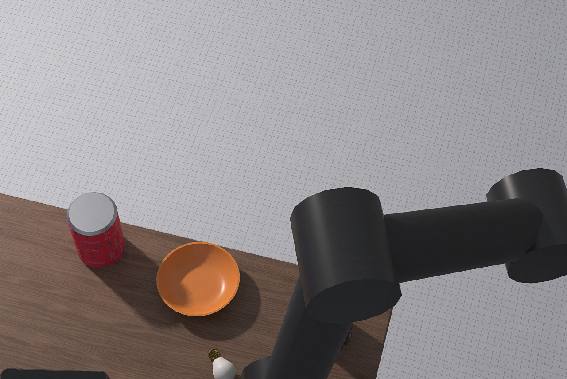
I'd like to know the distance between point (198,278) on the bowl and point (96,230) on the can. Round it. Estimated: 18cm.
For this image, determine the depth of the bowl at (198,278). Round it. 173cm, roughly.
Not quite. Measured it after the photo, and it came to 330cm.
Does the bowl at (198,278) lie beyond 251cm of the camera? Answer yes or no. Yes
